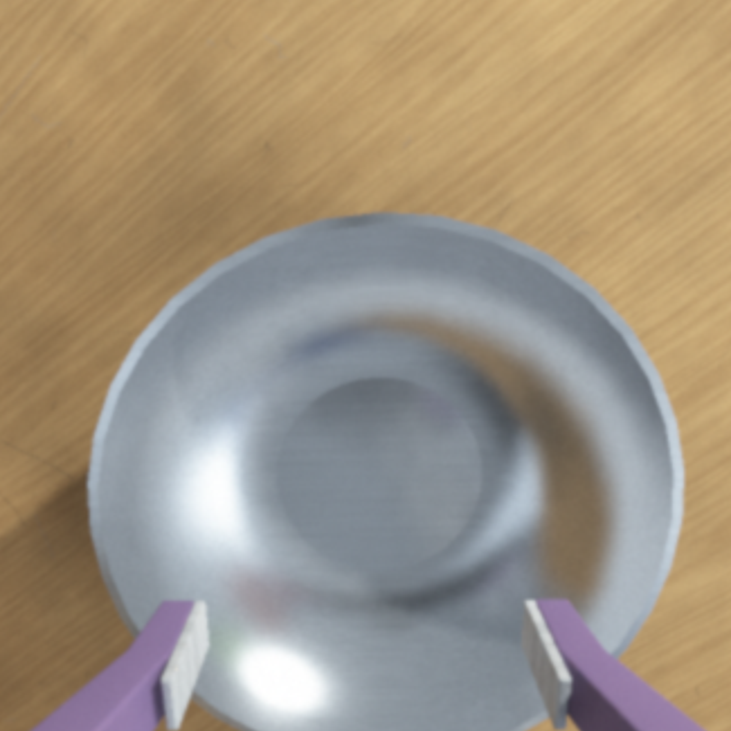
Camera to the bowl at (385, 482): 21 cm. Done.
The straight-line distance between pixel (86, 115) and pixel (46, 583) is 14 cm.
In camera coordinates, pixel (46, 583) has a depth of 22 cm.
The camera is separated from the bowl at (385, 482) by 21 cm.
